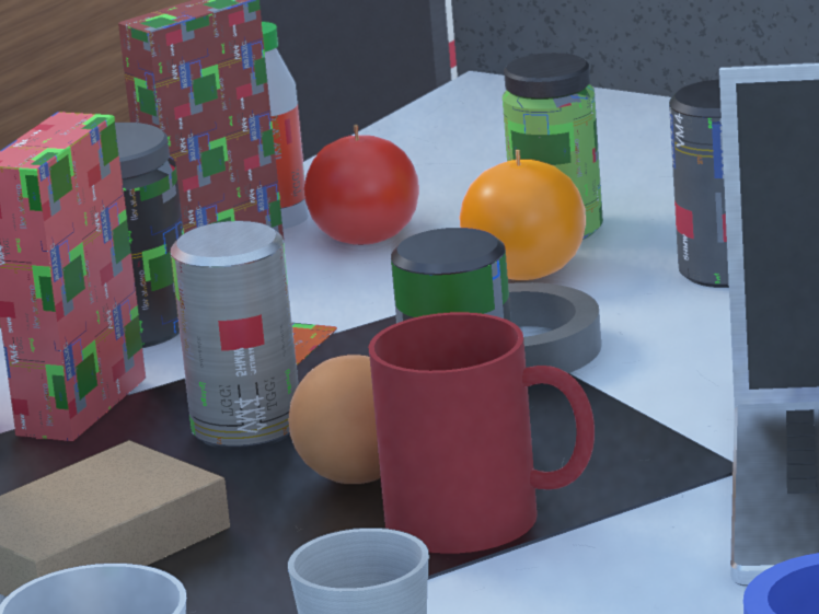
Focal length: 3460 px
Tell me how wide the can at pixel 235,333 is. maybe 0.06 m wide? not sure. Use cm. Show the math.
Distance from the camera ≈ 202.4 cm
Edge pixels: (181, 341), (291, 329)
Apparent size = √((291 − 181)² + (341 − 329)²) = 111 px
Actual size = distance from the camera × apparent size ÷ focal length = 202.4 × 111 ÷ 3460 = 6.5 cm
